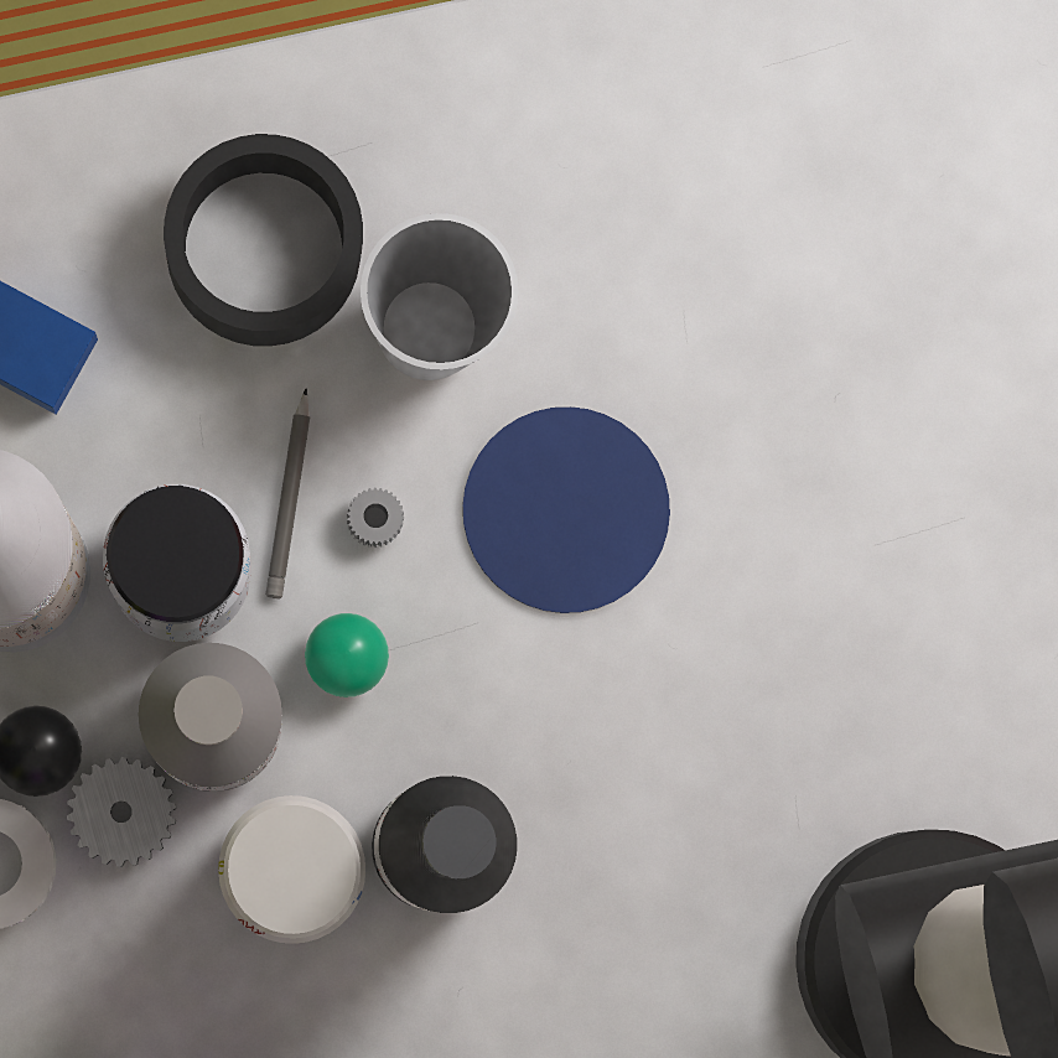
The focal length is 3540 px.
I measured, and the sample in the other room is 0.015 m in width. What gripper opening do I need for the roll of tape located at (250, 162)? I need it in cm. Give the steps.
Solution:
Distance from the camera ≈ 166.6 cm
Opposite edges: (164, 240), (362, 240)
Size in pixels = 362 − 164 = 198 px
Actual size = distance from the camera × size in pixels ÷ focal length = 166.6 × 198 ÷ 3540 = 9.3 cm
